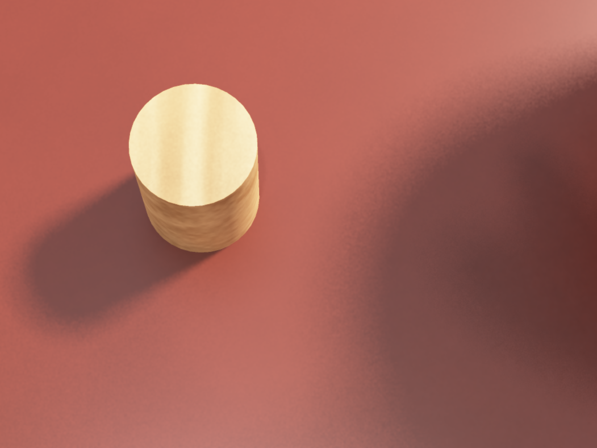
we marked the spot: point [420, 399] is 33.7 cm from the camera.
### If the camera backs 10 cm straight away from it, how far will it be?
43.7 cm

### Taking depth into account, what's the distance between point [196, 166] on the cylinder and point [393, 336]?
approx. 6.7 cm

